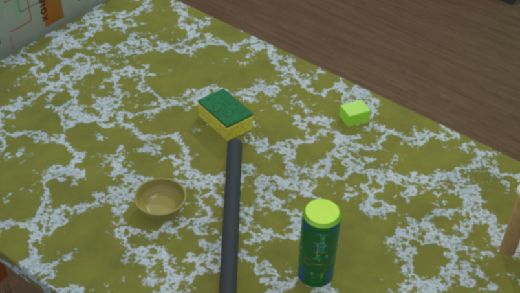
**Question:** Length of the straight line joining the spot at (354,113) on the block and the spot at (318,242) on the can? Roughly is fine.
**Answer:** ~15 inches

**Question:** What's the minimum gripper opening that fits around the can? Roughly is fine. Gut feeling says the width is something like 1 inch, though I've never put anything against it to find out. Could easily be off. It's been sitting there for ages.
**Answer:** I'd say 2 inches.

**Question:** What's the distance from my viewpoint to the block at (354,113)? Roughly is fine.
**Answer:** Around 54 inches.

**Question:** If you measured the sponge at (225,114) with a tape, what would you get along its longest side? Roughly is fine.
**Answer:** Approximately 4 inches.

